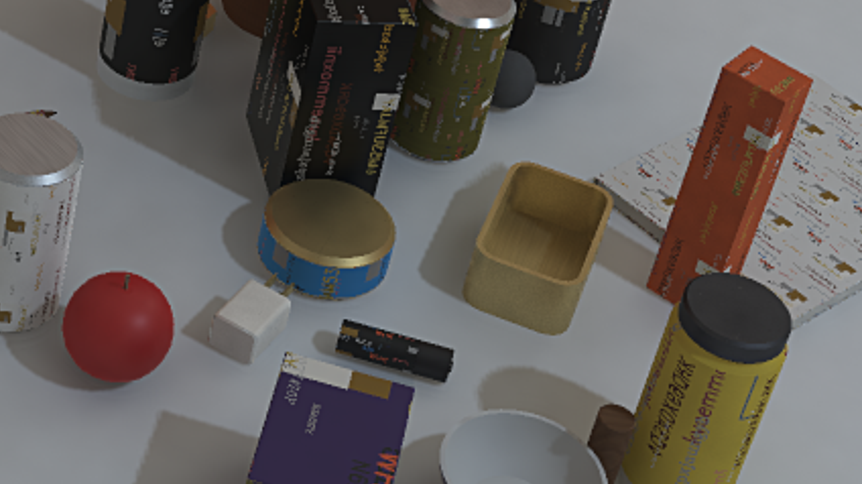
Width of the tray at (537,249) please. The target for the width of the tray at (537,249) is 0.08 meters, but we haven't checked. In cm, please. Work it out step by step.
Distance: about 155.7 cm
Opposite edges: (483, 227), (590, 267)
Size in pixels = sqrt((590 - 483)^2 + (267 - 227)^2) = 114 px
Focal length: about 2360 px
Physical size = distance * size in pixels / focal length = 155.7 * 114 / 2360 = 7.5 cm
